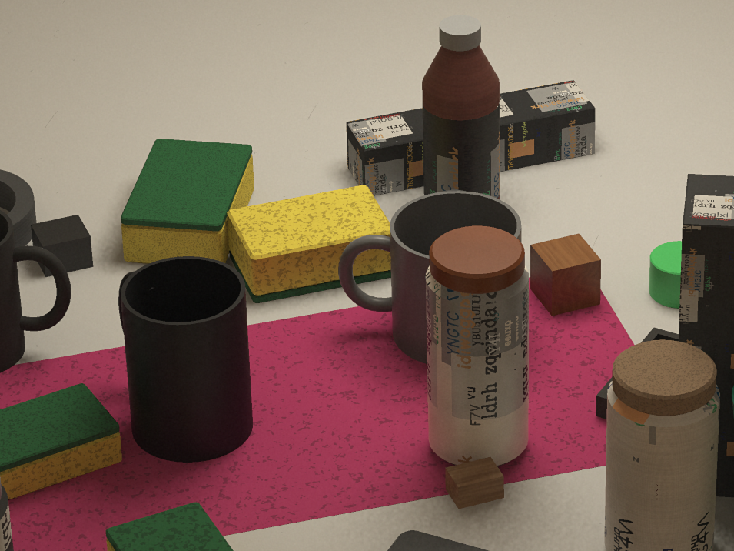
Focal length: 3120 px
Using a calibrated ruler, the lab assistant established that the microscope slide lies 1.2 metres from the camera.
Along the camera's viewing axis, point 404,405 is 2.11 metres out.
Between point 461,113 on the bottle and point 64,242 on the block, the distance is 0.3 metres.
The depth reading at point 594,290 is 2.2 metres.
